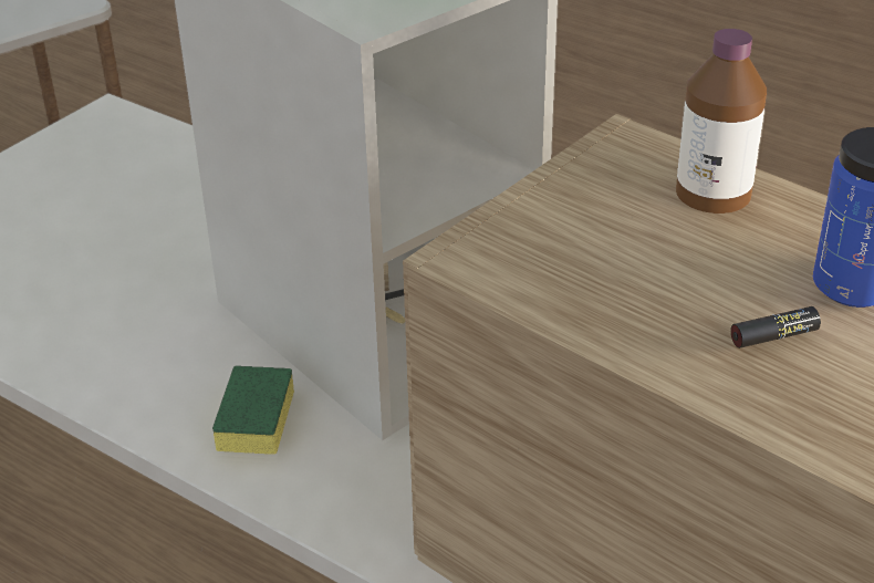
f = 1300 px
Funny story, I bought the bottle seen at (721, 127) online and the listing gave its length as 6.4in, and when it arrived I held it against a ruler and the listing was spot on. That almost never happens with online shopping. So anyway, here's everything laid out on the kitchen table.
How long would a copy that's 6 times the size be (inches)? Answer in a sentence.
It works out to 38.4in.
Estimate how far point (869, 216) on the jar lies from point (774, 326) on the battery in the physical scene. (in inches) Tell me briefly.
Straight line: 4.3in.
